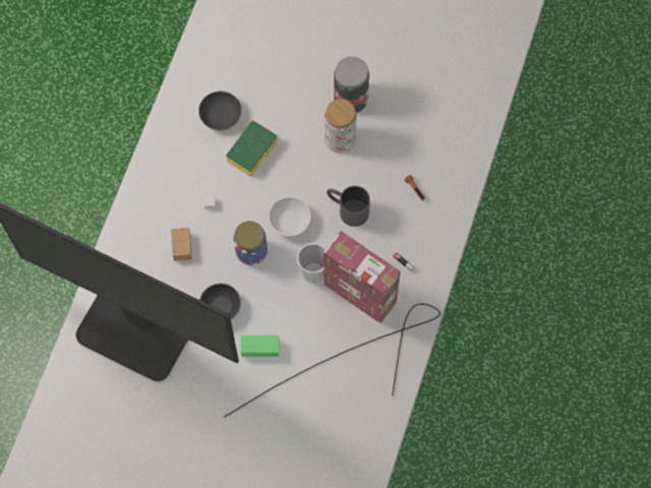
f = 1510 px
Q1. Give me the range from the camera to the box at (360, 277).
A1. 9.9 ft

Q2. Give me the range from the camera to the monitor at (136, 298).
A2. 9.6 ft

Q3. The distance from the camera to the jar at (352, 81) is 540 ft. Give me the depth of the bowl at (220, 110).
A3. 11 ft

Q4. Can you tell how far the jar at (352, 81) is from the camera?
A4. About 10.6 ft, going by the photo. Is 540 ft a typo?

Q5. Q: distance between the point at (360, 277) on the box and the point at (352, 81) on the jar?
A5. 1.5 ft

